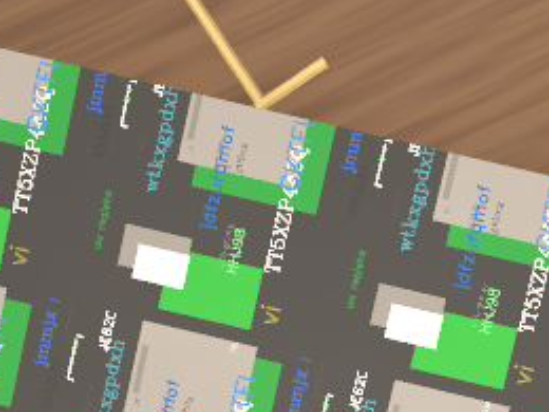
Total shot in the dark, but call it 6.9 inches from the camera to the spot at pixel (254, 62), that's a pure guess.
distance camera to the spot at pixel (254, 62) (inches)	8.4
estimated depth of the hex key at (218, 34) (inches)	8.3
